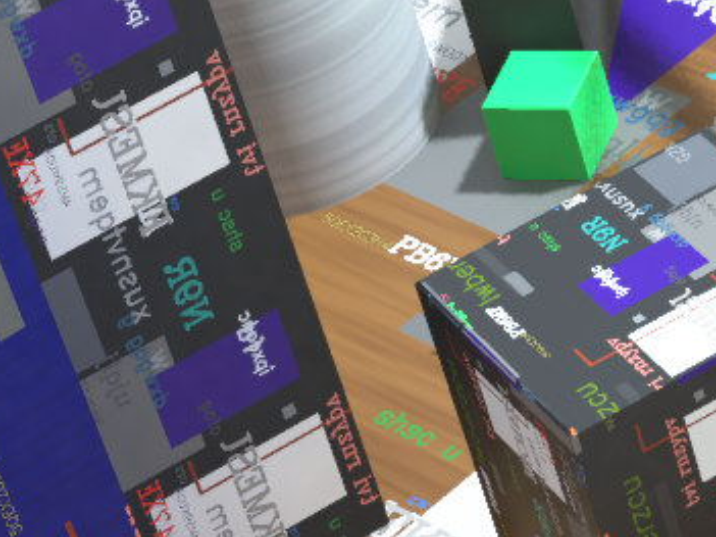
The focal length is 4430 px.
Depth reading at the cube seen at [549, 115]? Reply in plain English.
That's 111.3 centimeters.
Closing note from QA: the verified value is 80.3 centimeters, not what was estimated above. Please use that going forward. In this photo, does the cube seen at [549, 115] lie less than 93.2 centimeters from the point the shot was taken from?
Yep
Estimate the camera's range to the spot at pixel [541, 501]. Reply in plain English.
The camera is 64 centimeters from the spot at pixel [541, 501].
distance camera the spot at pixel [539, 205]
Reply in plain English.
It's 80.9 centimeters away.
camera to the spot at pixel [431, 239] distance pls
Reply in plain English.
It's 80.9 centimeters away.
